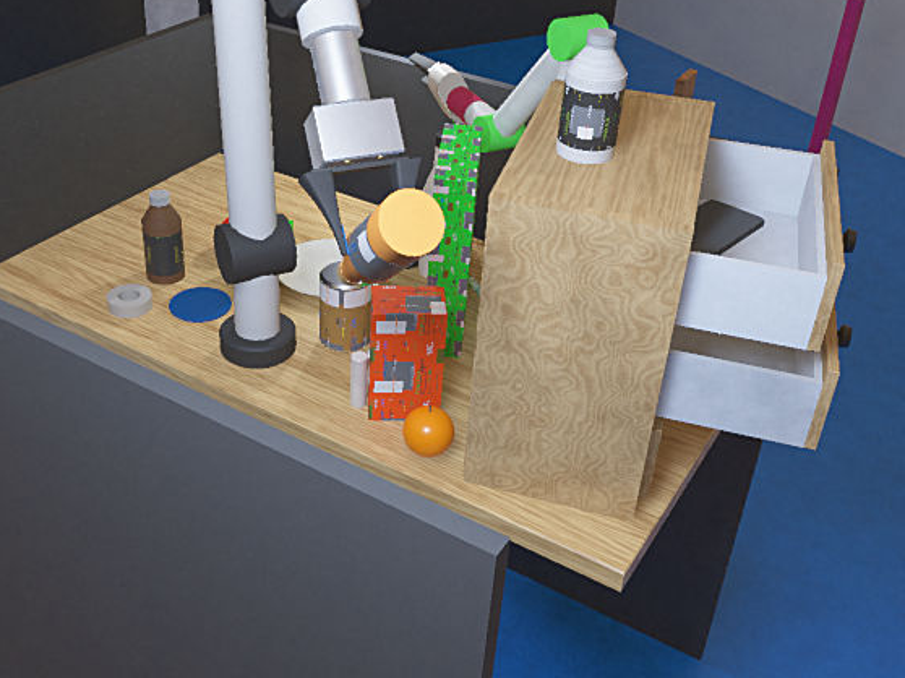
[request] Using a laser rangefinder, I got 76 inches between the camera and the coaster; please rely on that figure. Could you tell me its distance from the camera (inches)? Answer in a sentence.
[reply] Relative to the camera, the coaster sits at a depth of 76 inches.
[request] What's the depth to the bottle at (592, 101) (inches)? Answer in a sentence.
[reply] The camera sees the bottle at (592, 101) at a depth of 54 inches.
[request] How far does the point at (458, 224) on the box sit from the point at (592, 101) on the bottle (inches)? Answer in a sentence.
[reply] In the real scene, the point at (592, 101) on the bottle and the point at (458, 224) on the box are separated by 15 inches, point to point.
